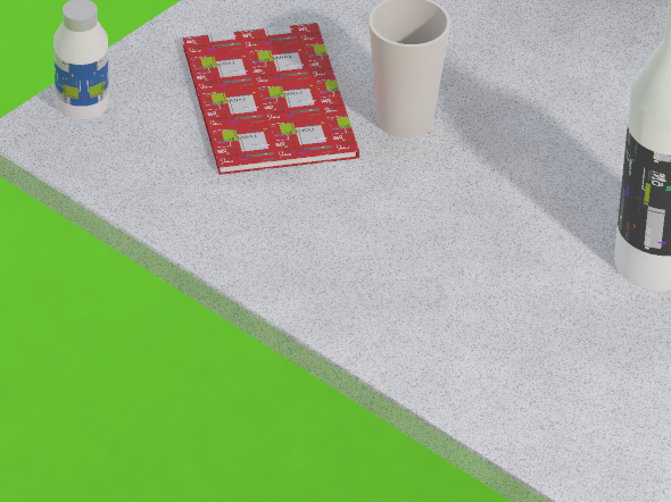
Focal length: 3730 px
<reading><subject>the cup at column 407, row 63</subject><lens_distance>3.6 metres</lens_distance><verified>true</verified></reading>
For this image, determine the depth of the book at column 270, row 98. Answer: roughly 3.7 metres
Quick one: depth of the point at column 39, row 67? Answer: roughly 4.91 metres
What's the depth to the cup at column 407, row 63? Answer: 3.6 metres
